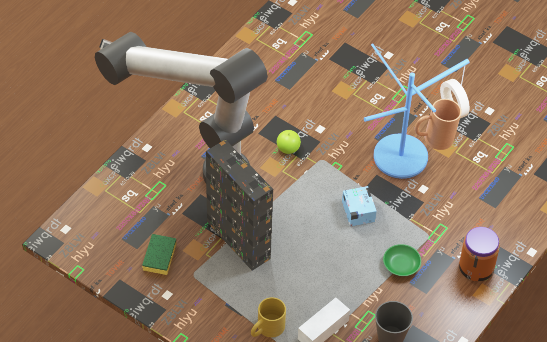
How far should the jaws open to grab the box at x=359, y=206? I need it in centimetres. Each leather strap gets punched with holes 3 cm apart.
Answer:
8 cm or so.
